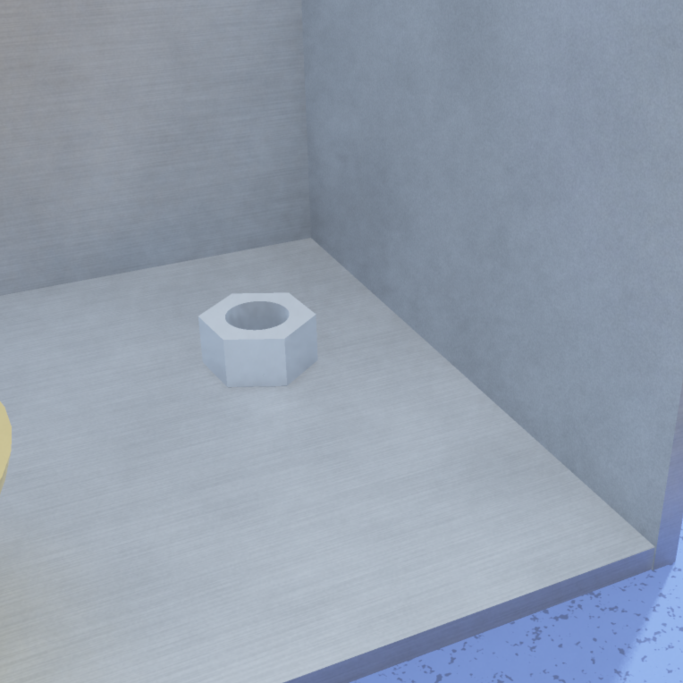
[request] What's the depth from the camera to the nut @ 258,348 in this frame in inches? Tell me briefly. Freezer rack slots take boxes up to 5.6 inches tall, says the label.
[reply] That's 13.3 inches.
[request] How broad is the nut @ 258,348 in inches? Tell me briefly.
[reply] Close to 1.4 inches.
